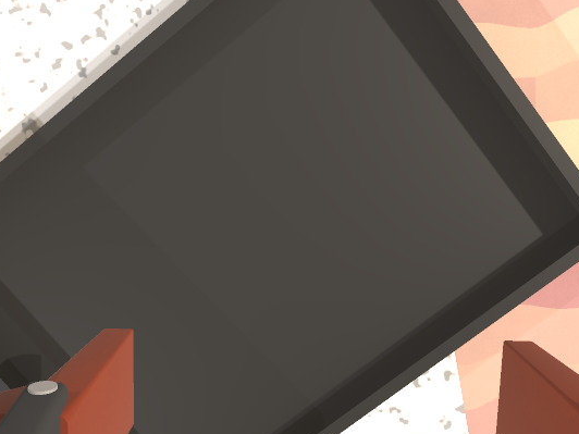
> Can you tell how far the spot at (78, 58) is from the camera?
Around 237 millimeters.
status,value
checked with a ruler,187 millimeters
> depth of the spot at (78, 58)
187 millimeters.
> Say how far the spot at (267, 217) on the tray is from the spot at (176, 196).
Around 28 millimeters.
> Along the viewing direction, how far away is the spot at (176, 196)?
Around 192 millimeters.
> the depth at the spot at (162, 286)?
Around 197 millimeters.
